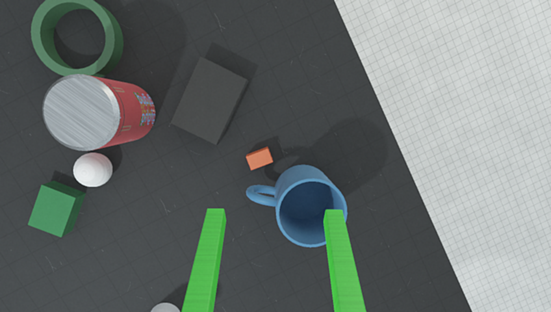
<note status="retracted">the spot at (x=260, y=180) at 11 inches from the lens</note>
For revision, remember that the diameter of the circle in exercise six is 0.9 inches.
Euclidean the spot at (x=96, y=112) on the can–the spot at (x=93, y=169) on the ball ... 4.3 inches
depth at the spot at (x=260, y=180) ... 17.1 inches
